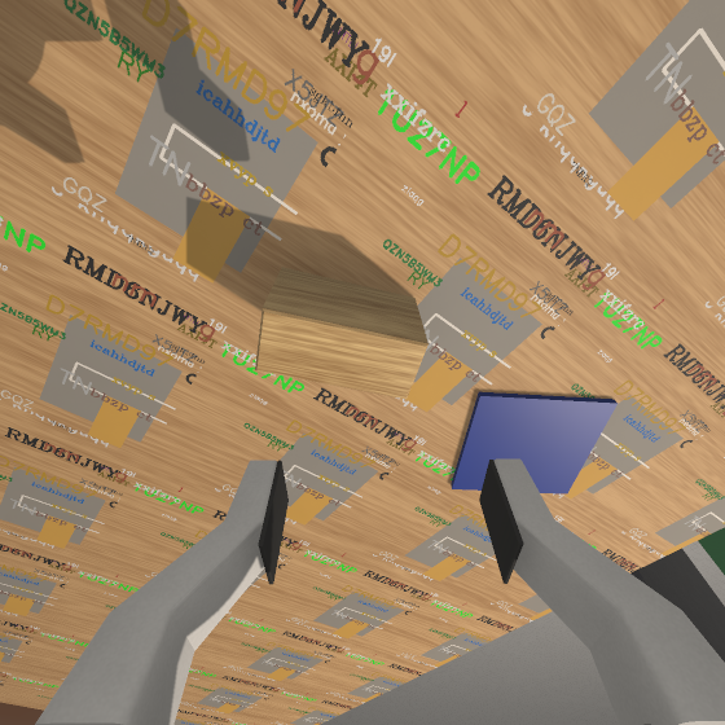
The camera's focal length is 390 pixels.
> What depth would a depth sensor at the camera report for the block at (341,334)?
18.7 centimeters
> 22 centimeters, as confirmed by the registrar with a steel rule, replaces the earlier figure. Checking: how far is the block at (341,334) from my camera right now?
22 centimeters
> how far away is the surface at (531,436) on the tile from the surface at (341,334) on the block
22.4 centimeters
